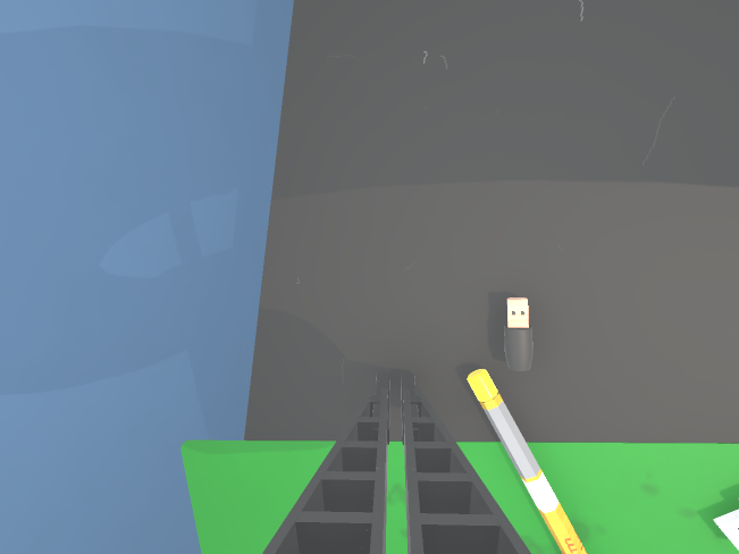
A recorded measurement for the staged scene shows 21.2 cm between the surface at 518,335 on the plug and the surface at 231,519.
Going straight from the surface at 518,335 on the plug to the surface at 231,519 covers 21.2 cm.
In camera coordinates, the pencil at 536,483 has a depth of 14 cm.
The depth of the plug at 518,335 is 13.6 cm.
